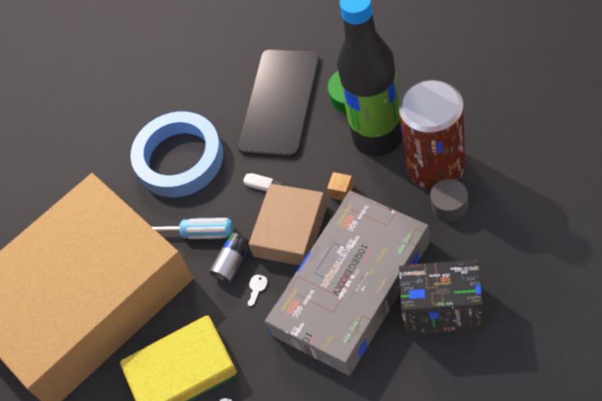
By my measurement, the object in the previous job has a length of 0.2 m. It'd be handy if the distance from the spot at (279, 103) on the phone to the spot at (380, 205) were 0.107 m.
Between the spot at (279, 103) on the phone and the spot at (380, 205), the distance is 0.21 m.
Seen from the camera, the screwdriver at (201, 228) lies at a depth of 1.094 m.
